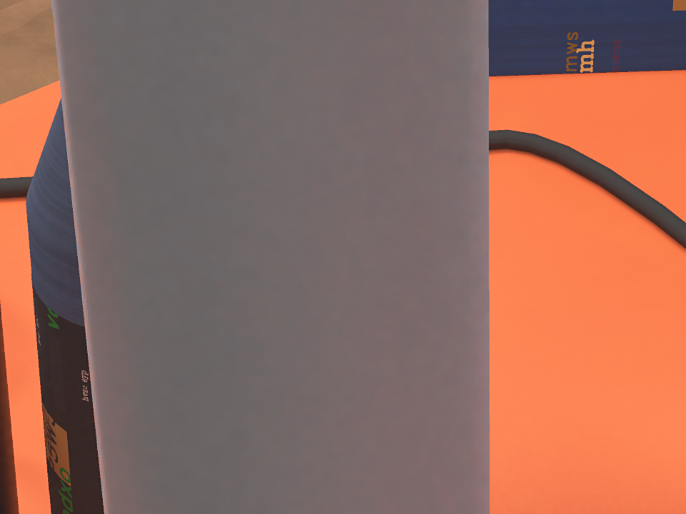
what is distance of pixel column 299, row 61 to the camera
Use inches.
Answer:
17.1 inches
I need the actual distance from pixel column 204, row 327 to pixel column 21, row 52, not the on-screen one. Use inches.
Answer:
87.9 inches
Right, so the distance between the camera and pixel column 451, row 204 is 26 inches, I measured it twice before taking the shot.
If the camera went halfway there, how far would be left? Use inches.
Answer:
13 inches
